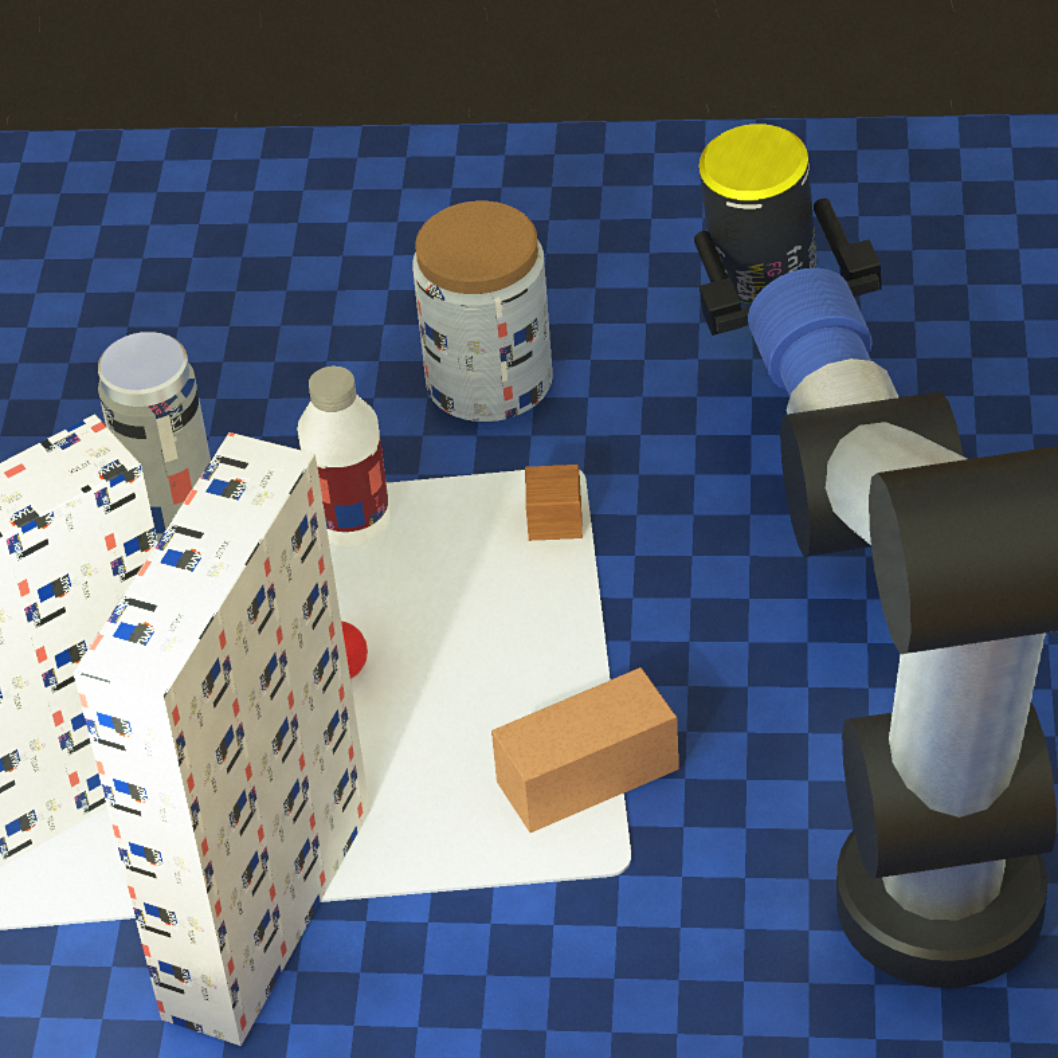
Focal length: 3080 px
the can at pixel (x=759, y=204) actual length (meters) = 0.11
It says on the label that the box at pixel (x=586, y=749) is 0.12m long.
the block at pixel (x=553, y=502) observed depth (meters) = 2.11
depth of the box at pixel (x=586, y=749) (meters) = 1.93
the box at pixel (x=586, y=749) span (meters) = 0.12
